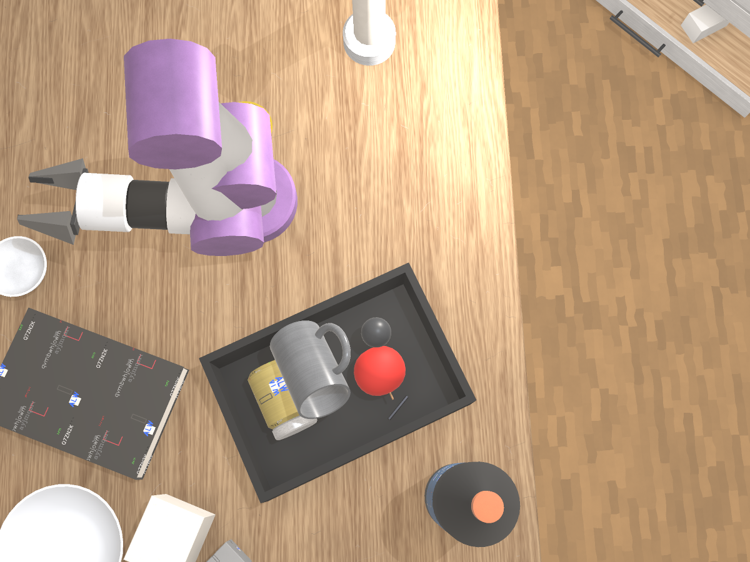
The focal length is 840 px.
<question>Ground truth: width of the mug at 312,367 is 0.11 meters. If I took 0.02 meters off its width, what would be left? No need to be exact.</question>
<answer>0.09 meters.</answer>
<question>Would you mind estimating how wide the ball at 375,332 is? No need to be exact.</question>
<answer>About 0.05 meters.</answer>
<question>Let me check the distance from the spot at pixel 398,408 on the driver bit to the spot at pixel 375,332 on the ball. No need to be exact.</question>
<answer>About 0.15 meters.</answer>
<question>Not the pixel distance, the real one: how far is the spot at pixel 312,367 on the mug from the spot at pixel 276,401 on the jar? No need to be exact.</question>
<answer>About 0.11 meters.</answer>
